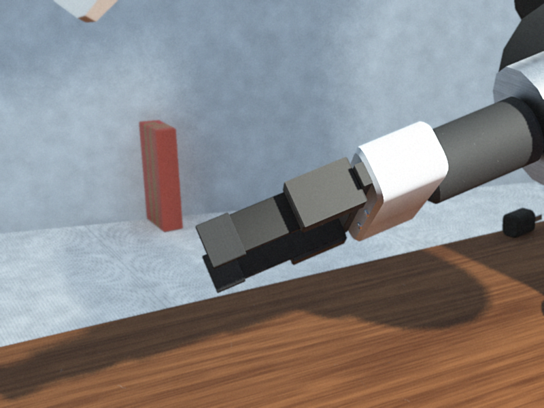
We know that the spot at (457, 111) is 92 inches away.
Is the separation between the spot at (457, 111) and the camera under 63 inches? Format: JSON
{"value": false}
